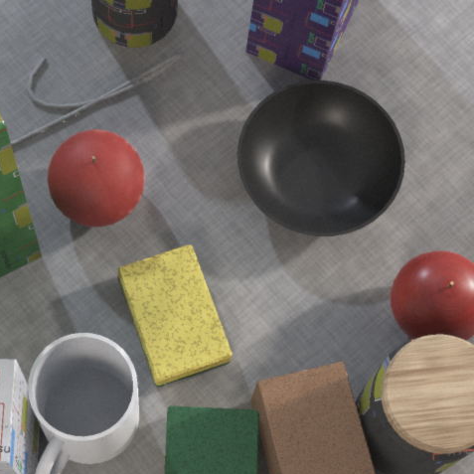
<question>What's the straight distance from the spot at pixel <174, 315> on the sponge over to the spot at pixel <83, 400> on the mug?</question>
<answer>9.8 cm.</answer>
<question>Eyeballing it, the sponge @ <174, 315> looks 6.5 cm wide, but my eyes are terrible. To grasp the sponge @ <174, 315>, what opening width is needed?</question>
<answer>6.4 cm.</answer>
